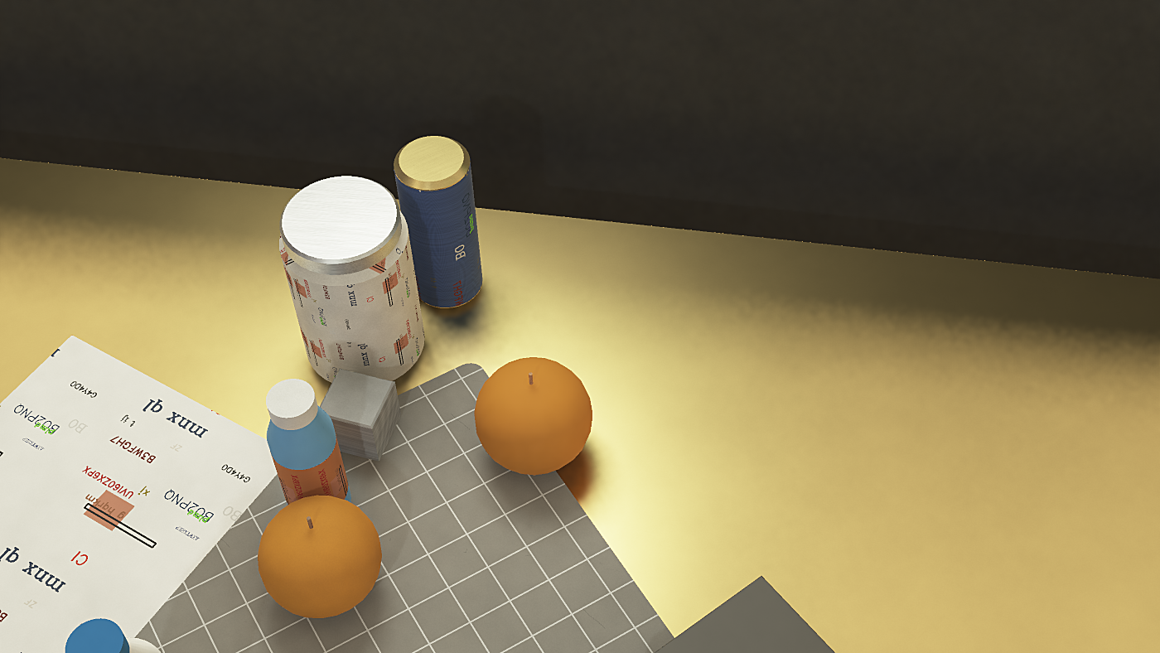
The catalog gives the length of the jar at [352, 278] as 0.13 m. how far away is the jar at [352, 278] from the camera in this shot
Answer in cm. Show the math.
Actual size ≈ 13.0 cm (from the question)
Edge pixels: (334, 178), (365, 374)
Apparent size = √((365 − 334)² + (374 − 178)²) = 198 px
Focal length ≈ 1470 px
Depth = focal length × actual size / apparent size = 1470 × 13.0 / 198 = 96.5 cm
